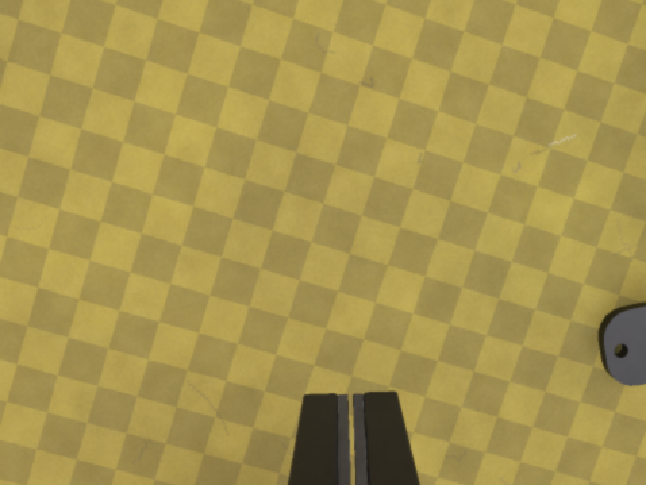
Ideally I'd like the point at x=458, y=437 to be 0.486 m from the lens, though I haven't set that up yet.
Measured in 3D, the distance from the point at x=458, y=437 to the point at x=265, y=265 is 0.071 m.
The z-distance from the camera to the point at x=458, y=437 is 0.184 m.
